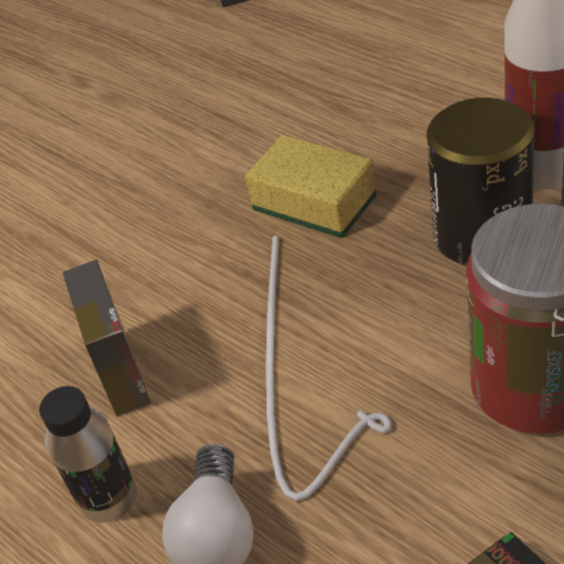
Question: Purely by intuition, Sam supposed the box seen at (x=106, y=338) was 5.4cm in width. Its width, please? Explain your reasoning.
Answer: Distance ≈ 71.2 cm
Edge pixels: (86, 345), (124, 331)
Size in pixels = sqrt((124 - 86)^2 + (345 - 331)^2) = 40 px
Focal length ≈ 1040 px
Real size = distance * size in pixels / focal length = 71.2 * 40 / 1040 = 2.7 cm
